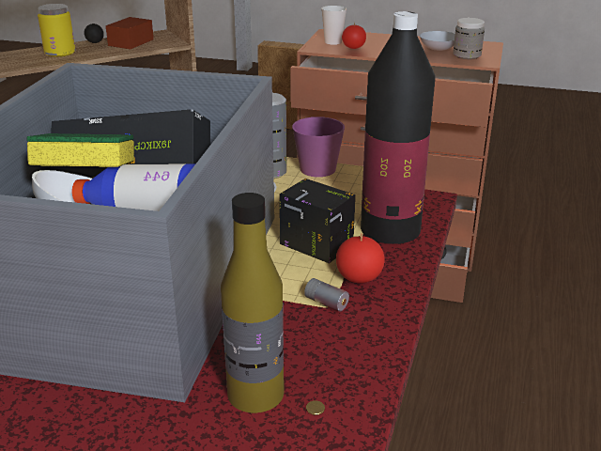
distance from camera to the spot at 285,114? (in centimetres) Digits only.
117.5
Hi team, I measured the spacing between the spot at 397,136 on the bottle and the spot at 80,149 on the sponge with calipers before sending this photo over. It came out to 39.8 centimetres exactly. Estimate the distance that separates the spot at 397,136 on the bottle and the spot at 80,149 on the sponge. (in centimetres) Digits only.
39.8
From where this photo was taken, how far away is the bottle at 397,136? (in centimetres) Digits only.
95.7
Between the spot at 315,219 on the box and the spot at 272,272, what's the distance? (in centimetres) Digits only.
29
